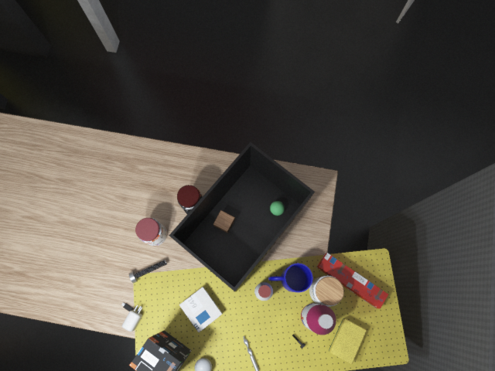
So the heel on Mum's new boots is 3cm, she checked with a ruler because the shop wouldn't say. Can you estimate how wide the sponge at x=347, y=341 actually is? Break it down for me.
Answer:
Distance from the camera ≈ 103.0 cm
Edges: (335, 335), (359, 346)
Apparent size = √((359 - 335)² + (346 - 335)²) = 26 px
Focal length ≈ 410 px
Physical size = distance from the camera · apparent size / focal length = 103.0 · 26 / 410 = 6.5 cm
